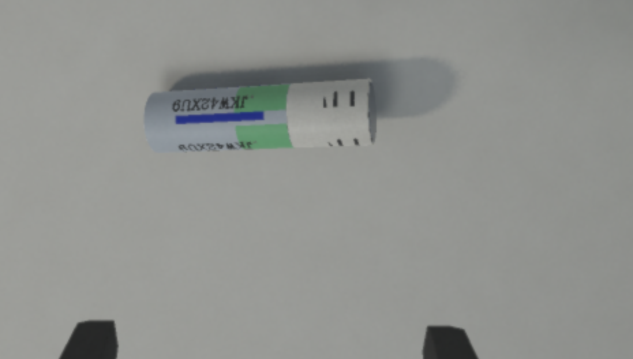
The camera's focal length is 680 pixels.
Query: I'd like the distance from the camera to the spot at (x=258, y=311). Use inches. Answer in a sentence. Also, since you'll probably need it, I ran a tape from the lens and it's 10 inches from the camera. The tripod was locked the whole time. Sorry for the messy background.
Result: It's 10 inches, as stated.
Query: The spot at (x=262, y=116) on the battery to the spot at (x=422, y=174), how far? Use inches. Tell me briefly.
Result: Straight line: 2.1 inches.
